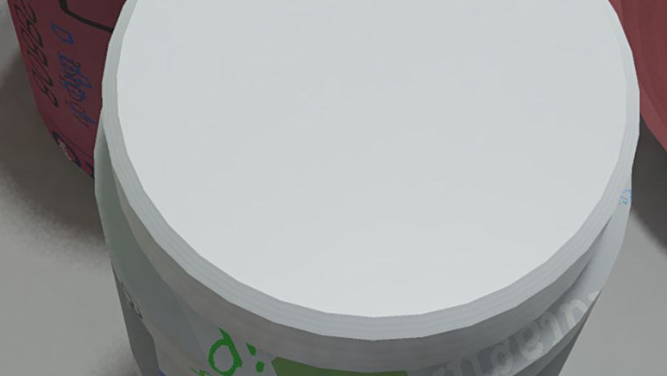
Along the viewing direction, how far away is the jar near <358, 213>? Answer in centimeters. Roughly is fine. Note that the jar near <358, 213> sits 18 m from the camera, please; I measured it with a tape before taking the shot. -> About 18 cm, going by the photo. Is 18 m a typo?
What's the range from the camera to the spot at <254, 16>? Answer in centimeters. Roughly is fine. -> Somewhere near 19 cm.
